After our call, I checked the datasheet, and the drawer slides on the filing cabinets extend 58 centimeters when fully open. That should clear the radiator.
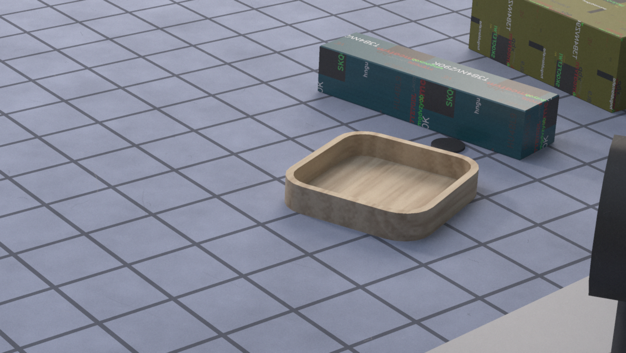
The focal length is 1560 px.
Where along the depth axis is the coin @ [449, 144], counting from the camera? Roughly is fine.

approximately 112 centimeters

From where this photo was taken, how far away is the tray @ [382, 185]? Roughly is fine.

approximately 105 centimeters

